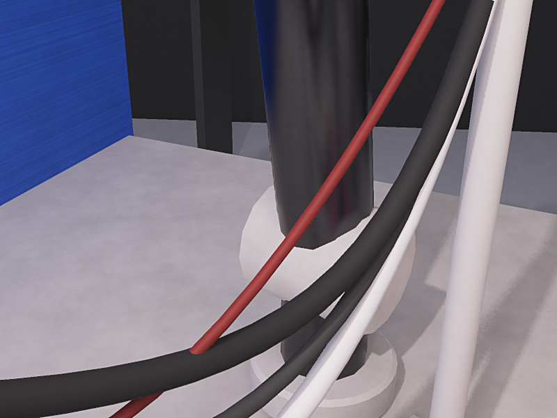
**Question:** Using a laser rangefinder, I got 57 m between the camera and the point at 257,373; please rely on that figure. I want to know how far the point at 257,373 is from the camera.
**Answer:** Roughly 57.4 cm. The 57 m figure must have the wrong number or unit.

